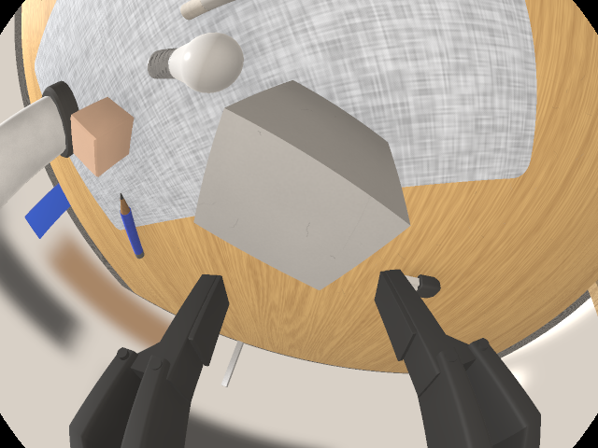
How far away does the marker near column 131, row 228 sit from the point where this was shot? 20.5 centimetres
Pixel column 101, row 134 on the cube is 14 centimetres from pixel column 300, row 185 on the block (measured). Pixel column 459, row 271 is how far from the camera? 14.2 centimetres
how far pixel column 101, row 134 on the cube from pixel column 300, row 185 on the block 14 centimetres
